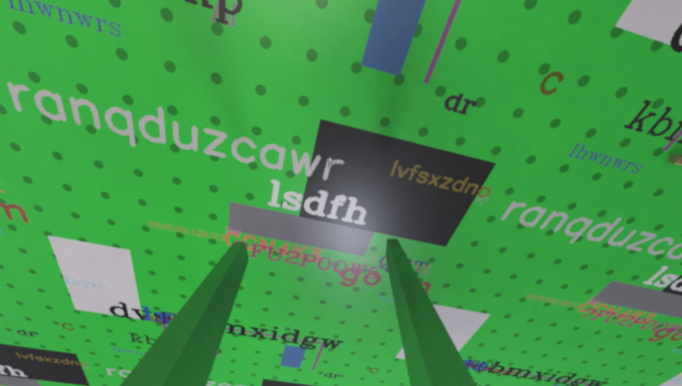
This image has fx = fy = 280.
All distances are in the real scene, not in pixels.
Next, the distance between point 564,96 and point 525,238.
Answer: roughly 8.4 cm
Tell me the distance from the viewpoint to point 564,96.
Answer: roughly 12.5 cm
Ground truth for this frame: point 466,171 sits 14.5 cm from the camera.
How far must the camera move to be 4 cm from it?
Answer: 10.5 cm
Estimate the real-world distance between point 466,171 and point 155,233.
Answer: roughly 18.2 cm
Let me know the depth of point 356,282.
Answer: roughly 19 cm
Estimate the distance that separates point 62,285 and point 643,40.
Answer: roughly 35 cm
